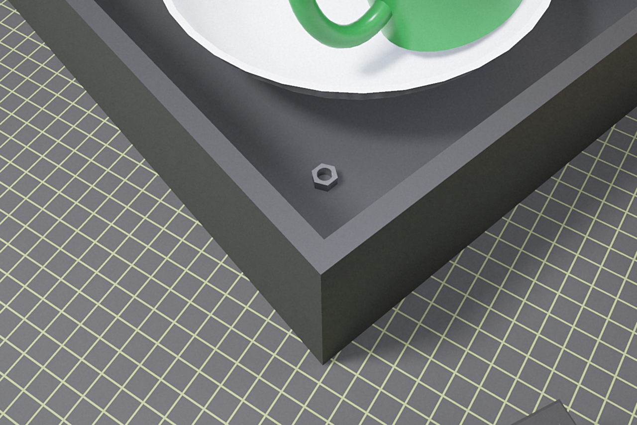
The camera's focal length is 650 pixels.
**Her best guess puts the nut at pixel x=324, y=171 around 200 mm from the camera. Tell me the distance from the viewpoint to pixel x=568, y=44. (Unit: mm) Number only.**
308

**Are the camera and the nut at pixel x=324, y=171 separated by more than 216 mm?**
Yep.

